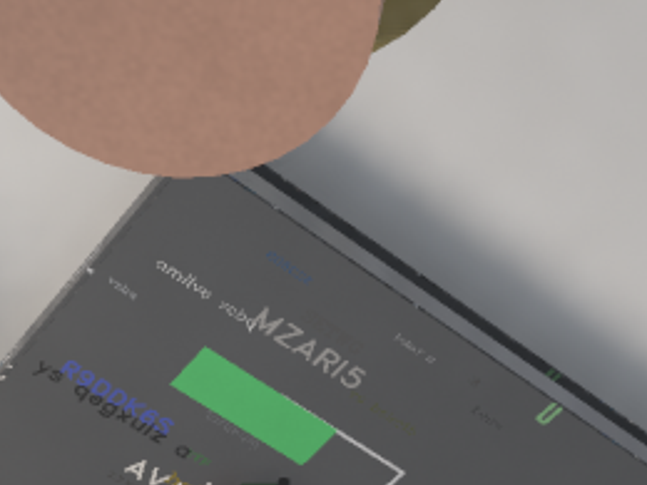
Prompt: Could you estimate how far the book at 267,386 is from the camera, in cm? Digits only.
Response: 23.6

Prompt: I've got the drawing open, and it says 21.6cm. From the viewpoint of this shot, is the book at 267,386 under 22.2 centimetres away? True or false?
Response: True

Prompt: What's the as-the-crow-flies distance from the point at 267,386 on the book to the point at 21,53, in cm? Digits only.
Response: 13.7

